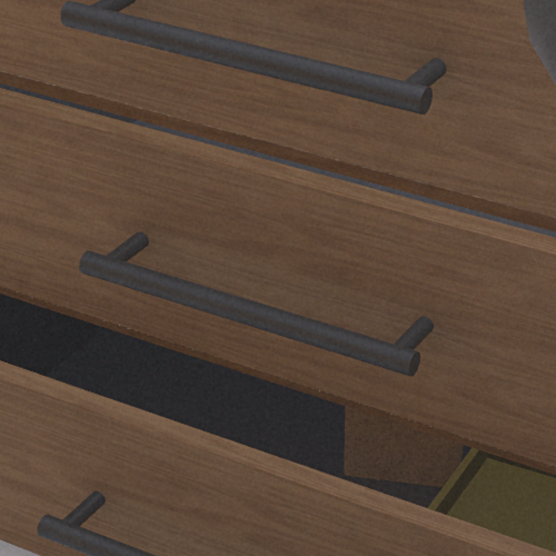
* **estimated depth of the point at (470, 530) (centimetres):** 76
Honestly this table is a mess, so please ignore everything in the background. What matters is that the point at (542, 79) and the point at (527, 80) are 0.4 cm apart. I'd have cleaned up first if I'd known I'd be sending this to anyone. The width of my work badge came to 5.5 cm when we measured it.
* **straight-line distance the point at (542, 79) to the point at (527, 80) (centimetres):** 0.4
